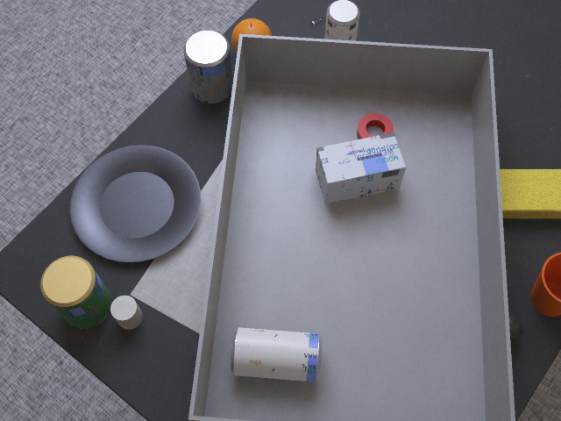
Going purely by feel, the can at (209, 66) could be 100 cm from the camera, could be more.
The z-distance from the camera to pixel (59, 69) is 227.6 cm.
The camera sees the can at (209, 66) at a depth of 111.5 cm.
